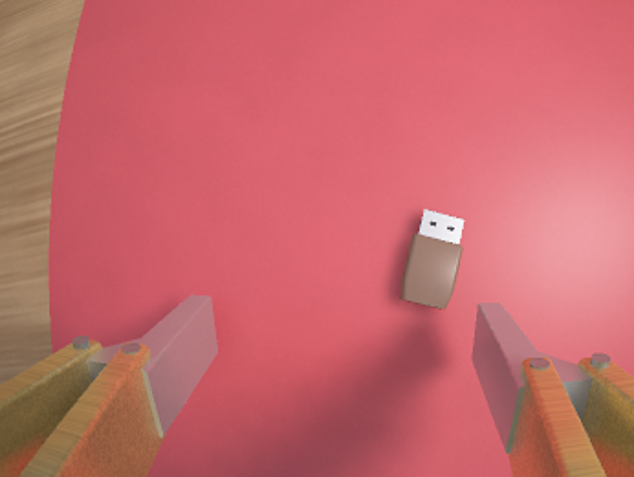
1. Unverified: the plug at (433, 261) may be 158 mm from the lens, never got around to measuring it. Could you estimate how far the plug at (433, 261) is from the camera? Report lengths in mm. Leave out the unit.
140
